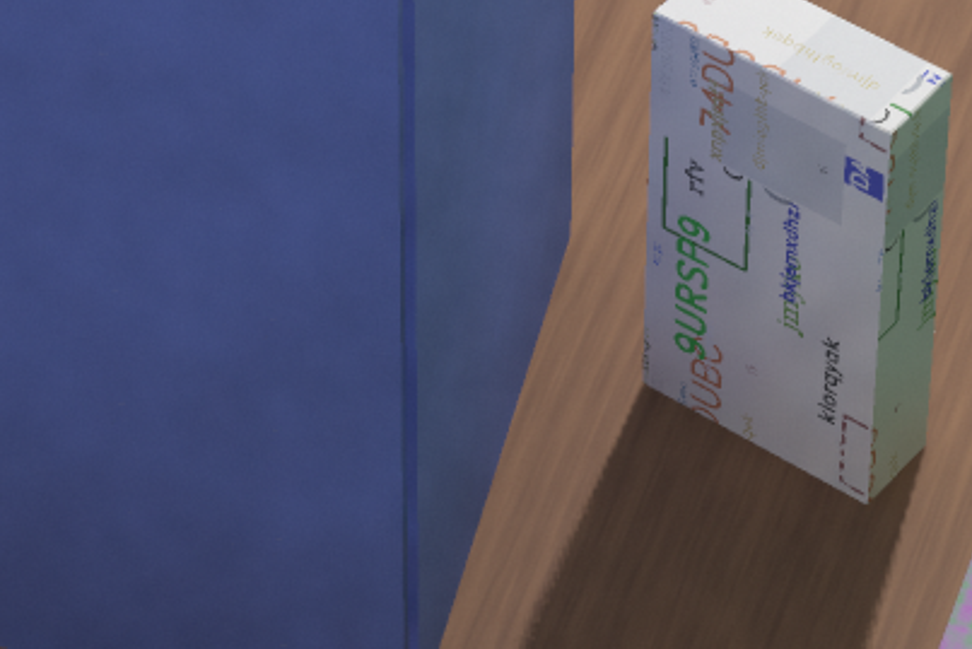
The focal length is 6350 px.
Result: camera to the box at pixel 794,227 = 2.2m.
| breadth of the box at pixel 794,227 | 0.1m. |
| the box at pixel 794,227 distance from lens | 2.2m. |
